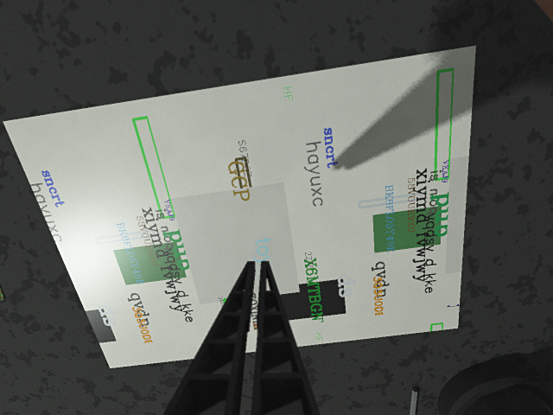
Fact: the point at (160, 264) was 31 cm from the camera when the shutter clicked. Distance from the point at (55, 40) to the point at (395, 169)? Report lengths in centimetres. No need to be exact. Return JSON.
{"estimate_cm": 29}
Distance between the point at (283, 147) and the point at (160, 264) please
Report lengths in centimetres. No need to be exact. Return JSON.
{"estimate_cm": 17}
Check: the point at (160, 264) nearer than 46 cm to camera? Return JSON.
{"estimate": true}
